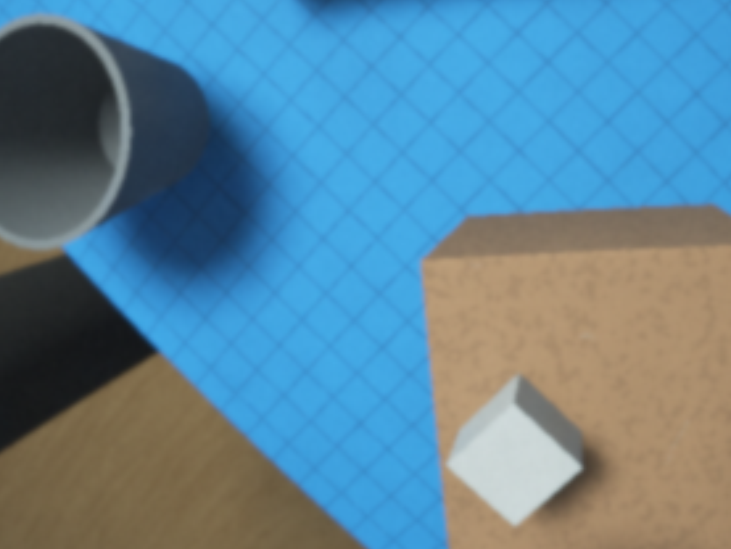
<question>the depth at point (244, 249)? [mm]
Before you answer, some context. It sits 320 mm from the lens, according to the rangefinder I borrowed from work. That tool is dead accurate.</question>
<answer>You said it's 320 mm.</answer>
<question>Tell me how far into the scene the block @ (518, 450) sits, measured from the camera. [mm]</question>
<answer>183 mm.</answer>
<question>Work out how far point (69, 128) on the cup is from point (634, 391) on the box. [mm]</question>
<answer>It comes to 236 mm.</answer>
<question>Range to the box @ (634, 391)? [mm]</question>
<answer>196 mm from the camera.</answer>
